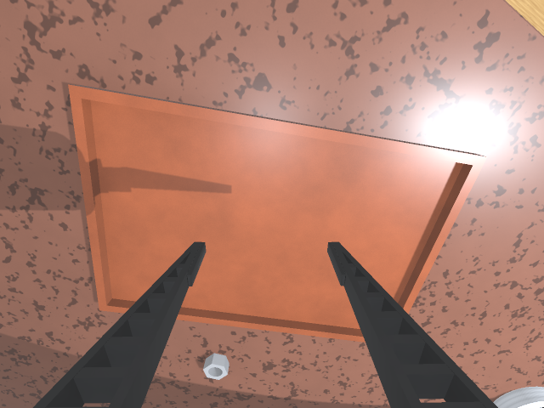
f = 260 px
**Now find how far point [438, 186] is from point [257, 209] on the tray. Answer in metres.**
The distance from point [257, 209] on the tray to point [438, 186] is 0.157 m.

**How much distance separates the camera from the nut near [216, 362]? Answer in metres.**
The distance between the lens and the nut near [216, 362] is 0.299 m.

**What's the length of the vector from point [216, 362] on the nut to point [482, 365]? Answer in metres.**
The vector from point [216, 362] on the nut to point [482, 365] has a length of 0.326 m.

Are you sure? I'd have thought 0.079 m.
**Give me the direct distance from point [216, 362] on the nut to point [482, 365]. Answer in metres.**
The 3D distance between point [216, 362] on the nut and point [482, 365] comes to 0.326 m.

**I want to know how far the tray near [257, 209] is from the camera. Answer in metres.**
The camera sees the tray near [257, 209] at a depth of 0.23 m.

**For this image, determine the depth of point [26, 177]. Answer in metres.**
Relative to the camera, point [26, 177] sits at a depth of 0.221 m.

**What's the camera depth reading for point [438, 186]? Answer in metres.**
The distance from the camera to point [438, 186] is 0.221 m.

